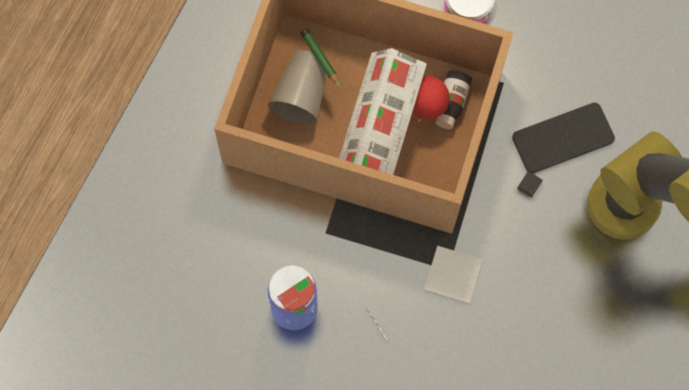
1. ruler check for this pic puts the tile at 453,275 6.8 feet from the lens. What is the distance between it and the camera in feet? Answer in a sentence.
The camera sees the tile at 453,275 at a depth of 6.8 feet.
